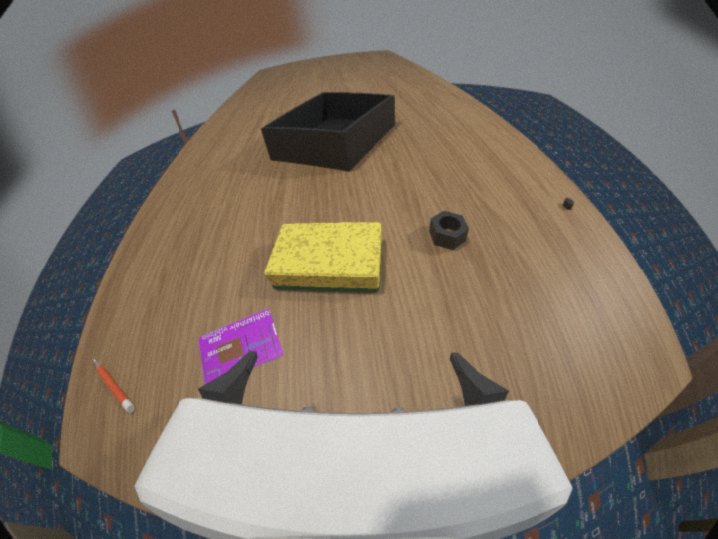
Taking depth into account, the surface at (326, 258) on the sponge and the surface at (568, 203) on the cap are 35.5 centimeters apart.
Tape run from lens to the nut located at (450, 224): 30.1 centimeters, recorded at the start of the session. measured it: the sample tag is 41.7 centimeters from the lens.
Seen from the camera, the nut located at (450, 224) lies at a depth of 30.1 centimeters.
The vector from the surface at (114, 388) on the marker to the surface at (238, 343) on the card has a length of 17.5 centimeters.
